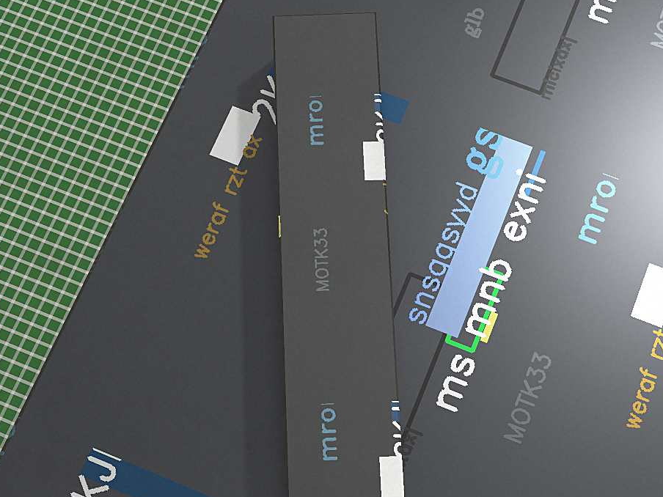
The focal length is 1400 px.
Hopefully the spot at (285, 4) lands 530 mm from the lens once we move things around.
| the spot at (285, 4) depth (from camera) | 664 mm |
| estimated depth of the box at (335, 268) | 577 mm |
